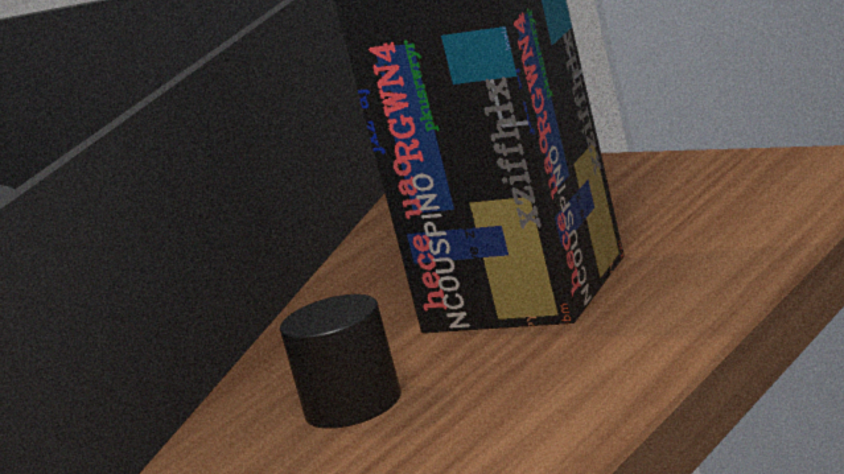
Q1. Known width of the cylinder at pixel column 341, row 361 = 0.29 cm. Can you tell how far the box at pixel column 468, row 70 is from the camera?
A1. 69.6 cm

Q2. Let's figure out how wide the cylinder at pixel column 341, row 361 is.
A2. I think there's been a mix-up: it looks like 3.7 cm, not 0.29 cm.

